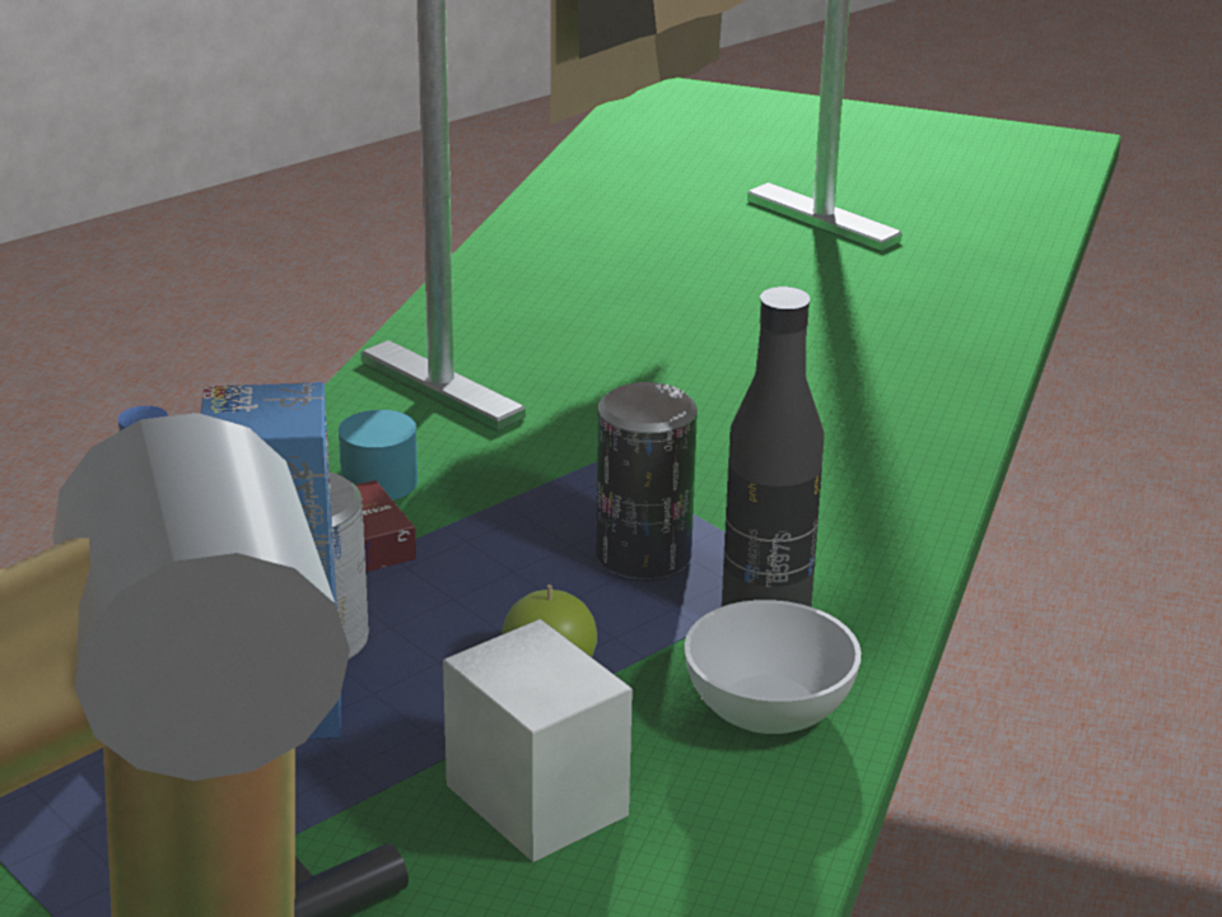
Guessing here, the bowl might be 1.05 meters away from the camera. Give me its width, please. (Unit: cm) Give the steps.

Depth ~ 131.0 cm
Endpoints: (688, 666), (858, 666)
Size in pixels = 858 - 688 = 170 px
Focal length ~ 2150 px
Real size = depth * size in pixels / focal length = 131.0 * 170 / 2150 = 10.4 cm
